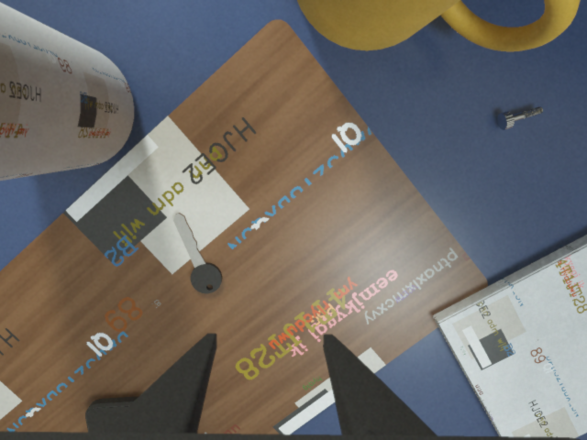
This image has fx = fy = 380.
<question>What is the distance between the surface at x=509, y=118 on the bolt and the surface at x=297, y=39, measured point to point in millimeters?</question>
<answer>123 millimeters</answer>
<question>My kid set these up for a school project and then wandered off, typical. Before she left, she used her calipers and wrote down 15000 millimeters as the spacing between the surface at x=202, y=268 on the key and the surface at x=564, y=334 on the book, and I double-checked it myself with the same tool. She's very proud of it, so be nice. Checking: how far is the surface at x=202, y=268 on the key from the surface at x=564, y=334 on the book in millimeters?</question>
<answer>I think there's been a mix-up: it looks like 224 millimeters, not 15000 millimeters.</answer>
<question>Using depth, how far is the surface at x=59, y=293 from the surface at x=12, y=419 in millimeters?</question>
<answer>100 millimeters</answer>
